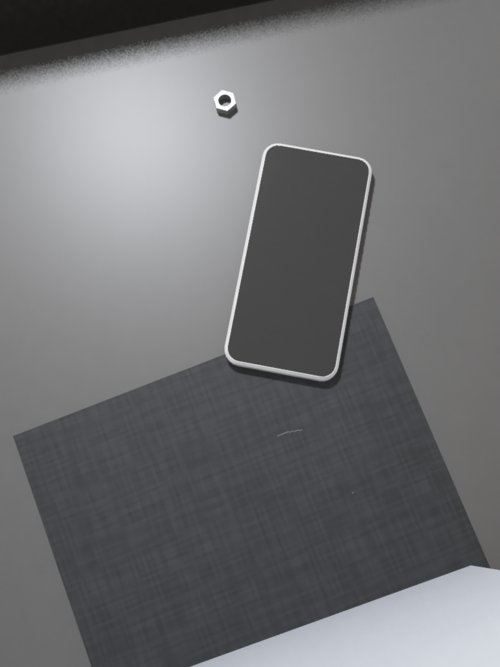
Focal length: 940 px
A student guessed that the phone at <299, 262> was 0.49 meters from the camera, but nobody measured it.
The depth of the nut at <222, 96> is 0.62 meters.
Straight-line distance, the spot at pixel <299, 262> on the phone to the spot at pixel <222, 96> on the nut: 0.13 meters.
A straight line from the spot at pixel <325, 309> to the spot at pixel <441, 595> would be 0.19 meters long.
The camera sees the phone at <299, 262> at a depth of 0.59 meters.
